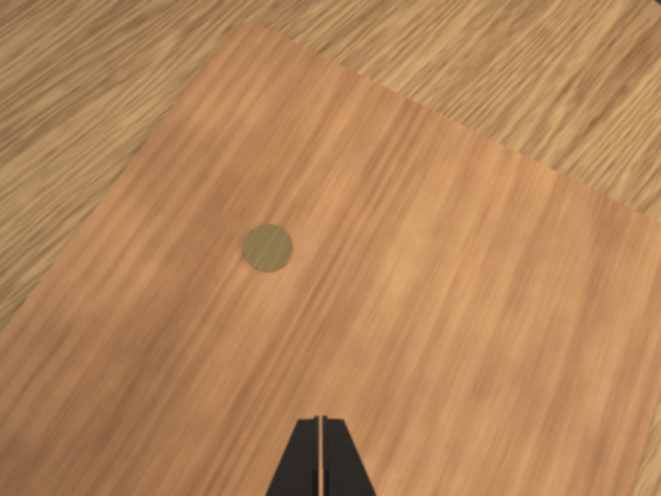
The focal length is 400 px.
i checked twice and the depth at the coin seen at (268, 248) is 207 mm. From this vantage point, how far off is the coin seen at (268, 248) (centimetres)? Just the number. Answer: 20.7
